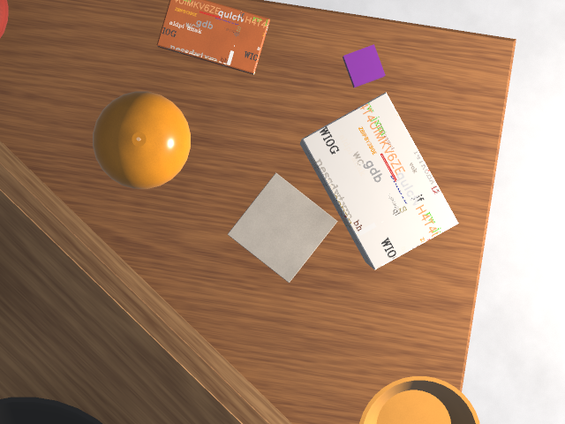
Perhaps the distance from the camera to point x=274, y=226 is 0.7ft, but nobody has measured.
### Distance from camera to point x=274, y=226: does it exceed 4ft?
Yes

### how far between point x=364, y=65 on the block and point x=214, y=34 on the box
Somewhere around 0.4ft.

